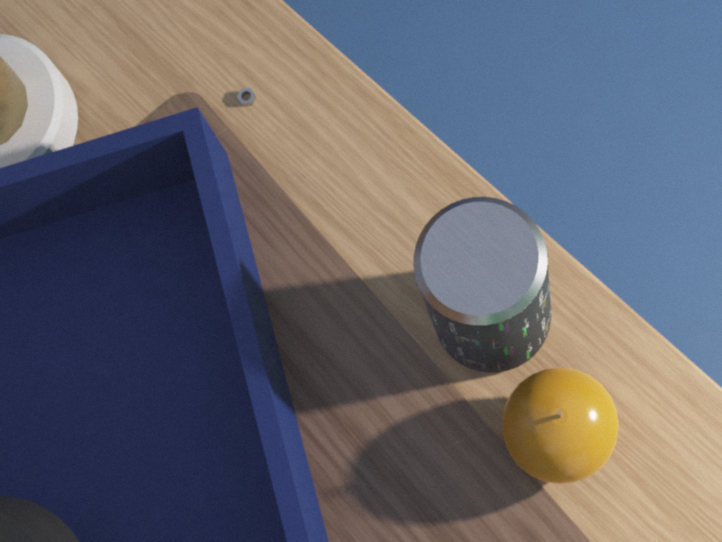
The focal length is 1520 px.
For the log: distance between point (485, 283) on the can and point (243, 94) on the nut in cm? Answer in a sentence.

Measured in 3D, the distance from point (485, 283) on the can to point (243, 94) on the nut is 24.6 centimetres.

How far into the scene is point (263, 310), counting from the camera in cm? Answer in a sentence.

The distance between the lens and point (263, 310) is 86 centimetres.

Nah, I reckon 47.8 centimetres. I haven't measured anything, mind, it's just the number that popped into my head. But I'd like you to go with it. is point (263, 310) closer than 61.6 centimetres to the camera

nope

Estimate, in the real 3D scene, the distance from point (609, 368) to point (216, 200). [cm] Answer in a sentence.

Going straight from point (609, 368) to point (216, 200) covers 23.6 centimetres.

